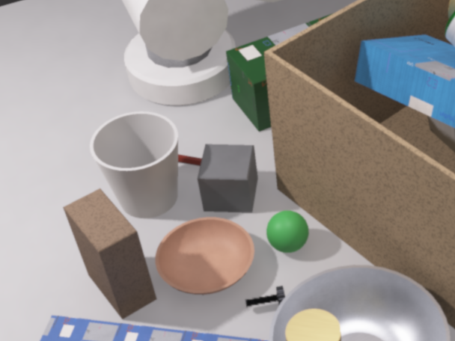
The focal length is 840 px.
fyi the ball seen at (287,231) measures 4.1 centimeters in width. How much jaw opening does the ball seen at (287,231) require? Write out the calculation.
Real size ~ 4.1 cm, as given
Answer: 4.1 cm
